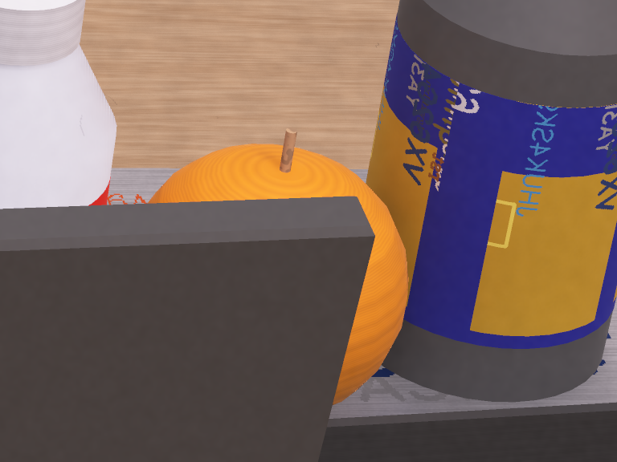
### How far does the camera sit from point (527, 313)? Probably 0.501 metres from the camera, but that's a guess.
Roughly 0.847 metres.

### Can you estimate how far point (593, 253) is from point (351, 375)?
Roughly 0.068 metres.

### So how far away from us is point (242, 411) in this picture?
Roughly 0.486 metres.

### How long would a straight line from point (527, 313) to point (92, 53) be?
Roughly 2.068 metres.

